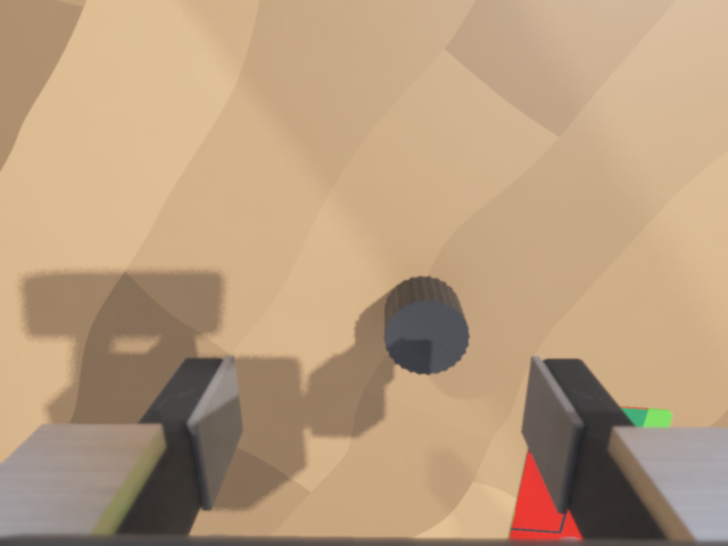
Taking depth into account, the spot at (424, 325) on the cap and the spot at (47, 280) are 146 millimeters apart.
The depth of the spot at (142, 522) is 65 millimeters.
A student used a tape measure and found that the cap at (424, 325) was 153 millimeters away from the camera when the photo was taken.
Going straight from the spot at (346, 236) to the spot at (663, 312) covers 121 millimeters.
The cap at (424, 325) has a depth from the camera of 153 millimeters.
